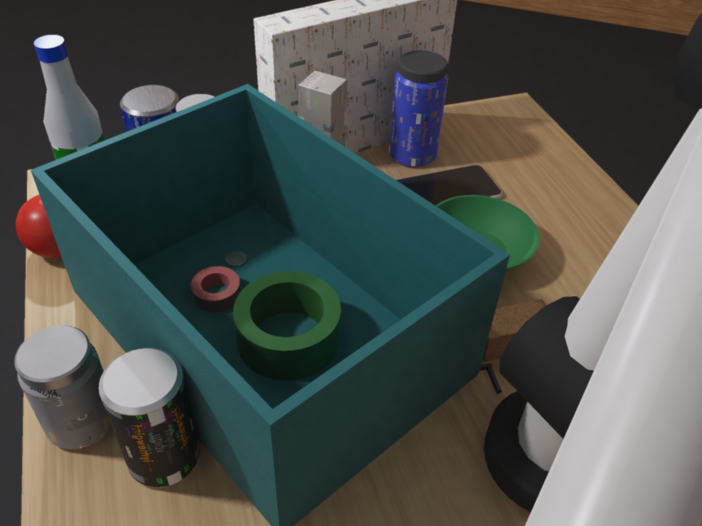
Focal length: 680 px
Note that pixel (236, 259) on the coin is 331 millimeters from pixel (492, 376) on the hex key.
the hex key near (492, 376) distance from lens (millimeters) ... 711
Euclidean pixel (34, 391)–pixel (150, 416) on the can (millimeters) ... 119
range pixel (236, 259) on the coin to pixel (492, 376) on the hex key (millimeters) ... 331
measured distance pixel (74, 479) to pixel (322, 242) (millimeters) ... 371
